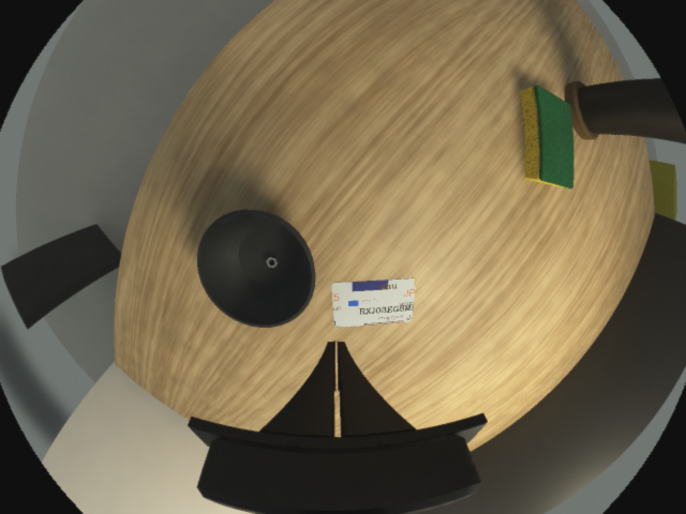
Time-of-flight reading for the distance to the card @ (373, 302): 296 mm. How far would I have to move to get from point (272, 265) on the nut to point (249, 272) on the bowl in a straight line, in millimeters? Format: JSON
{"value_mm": 36}

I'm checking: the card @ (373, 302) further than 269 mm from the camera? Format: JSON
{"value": true}

